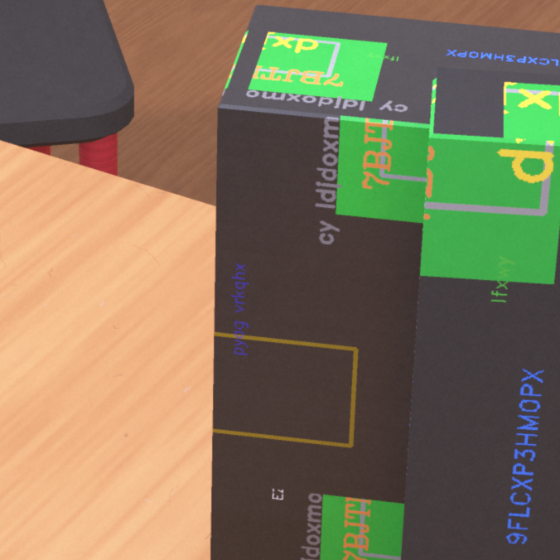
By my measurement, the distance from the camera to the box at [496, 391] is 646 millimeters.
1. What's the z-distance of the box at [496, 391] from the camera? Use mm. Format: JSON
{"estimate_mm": 646}
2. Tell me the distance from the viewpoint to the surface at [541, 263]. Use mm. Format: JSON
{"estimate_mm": 625}
